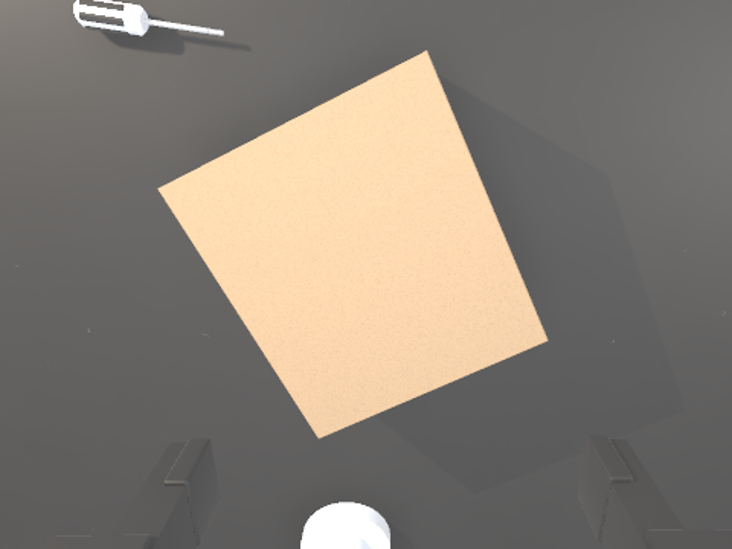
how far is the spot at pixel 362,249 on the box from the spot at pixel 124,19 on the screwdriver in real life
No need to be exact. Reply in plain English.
Straight line: 0.22 m.

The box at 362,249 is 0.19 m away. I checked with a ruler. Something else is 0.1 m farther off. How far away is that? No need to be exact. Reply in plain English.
That would be 0.29 m.

